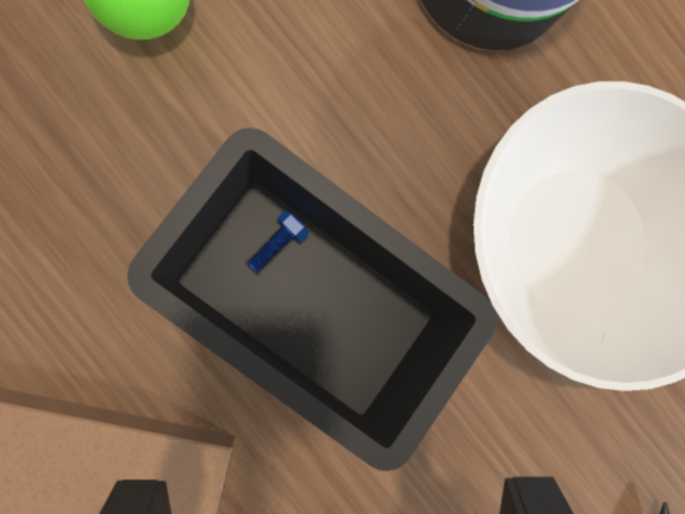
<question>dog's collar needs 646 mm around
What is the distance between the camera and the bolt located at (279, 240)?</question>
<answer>roughly 234 mm</answer>
